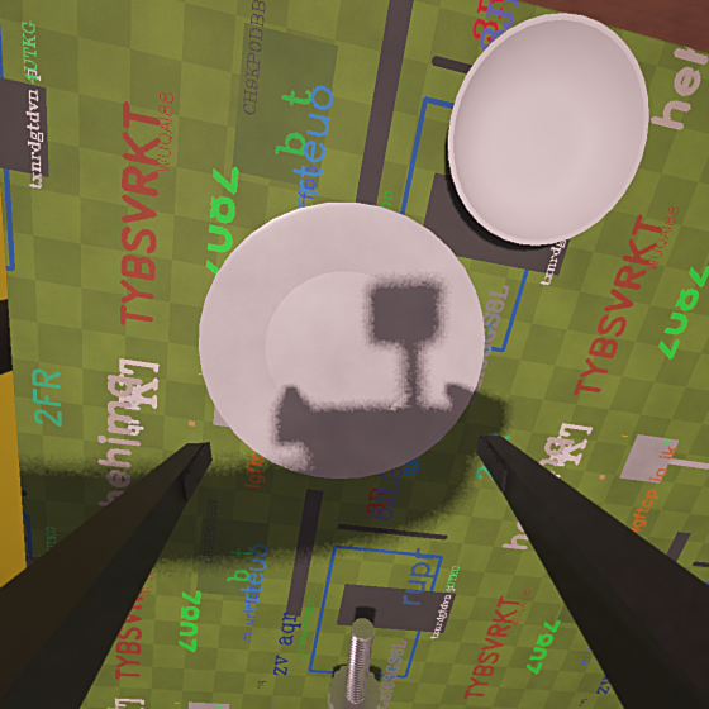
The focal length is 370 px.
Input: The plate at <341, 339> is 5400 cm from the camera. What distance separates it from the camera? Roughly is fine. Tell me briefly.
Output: About 26 cm, going by the photo. Is 5400 cm a typo?
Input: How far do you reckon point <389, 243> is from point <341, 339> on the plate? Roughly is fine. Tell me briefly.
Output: Straight line: 7 cm.
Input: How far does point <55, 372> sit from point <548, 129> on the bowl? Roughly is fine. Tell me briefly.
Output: It's about 38 cm.
